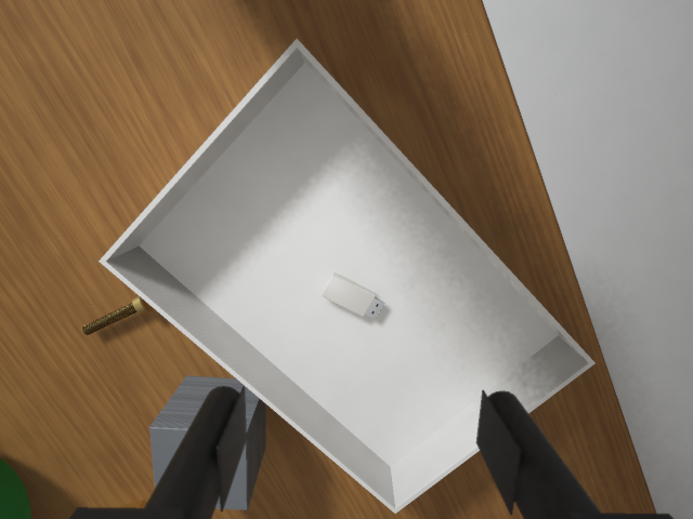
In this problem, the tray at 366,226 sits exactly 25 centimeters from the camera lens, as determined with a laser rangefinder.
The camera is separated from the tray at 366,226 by 25 centimeters.
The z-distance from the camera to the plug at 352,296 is 25 centimeters.
